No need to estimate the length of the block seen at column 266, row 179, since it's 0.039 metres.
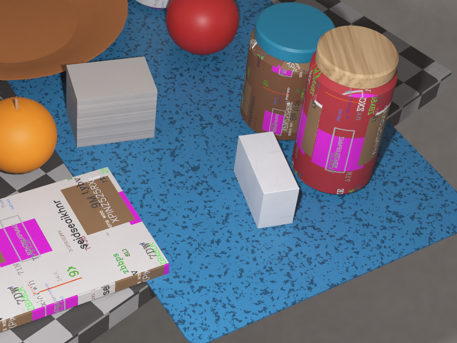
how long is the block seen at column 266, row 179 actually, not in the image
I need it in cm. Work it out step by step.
Actual size ~ 3.9 cm (as stated)
So the length is 3.9 cm.
